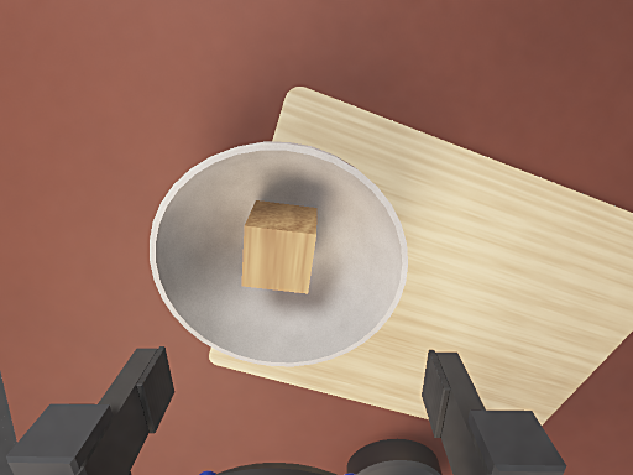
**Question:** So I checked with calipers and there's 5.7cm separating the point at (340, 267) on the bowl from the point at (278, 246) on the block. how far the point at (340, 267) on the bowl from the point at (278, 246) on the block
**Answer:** Straight line: 5.7cm.

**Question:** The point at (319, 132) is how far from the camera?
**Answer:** It's 20.6cm away.

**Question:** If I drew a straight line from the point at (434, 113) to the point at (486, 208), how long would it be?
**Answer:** It comes to 7cm.

